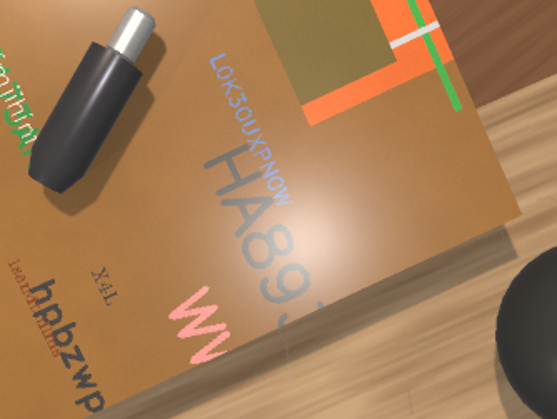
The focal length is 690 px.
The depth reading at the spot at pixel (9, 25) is 19.2 cm.
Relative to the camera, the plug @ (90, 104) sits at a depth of 17.8 cm.
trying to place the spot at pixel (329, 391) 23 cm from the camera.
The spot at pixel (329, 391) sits 21.7 cm from the camera.
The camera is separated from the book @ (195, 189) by 19.4 cm.
